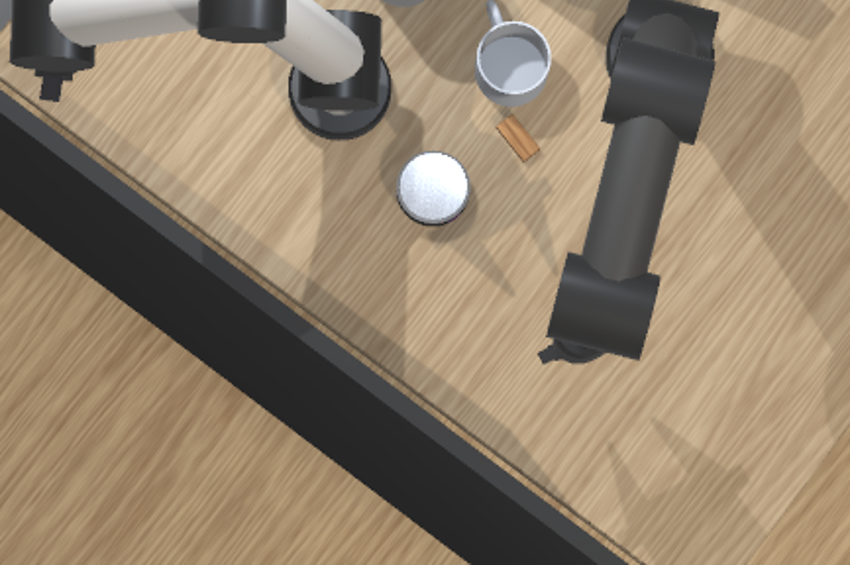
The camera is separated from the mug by 5.48 m.
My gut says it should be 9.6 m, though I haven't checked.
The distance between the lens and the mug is 5.48 m.
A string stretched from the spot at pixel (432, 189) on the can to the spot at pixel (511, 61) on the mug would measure 0.18 m.
